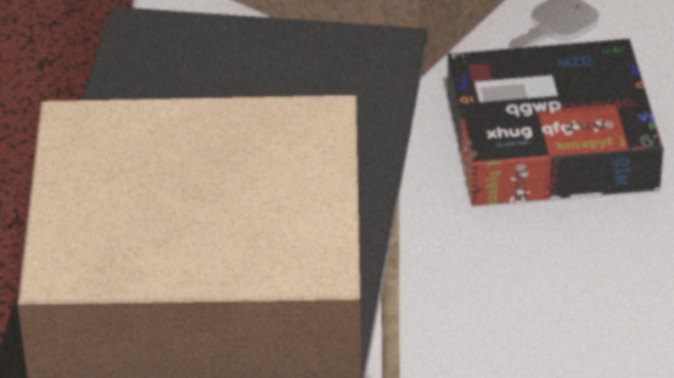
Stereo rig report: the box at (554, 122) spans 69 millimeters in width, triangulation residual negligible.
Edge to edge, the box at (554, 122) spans 69 millimeters.
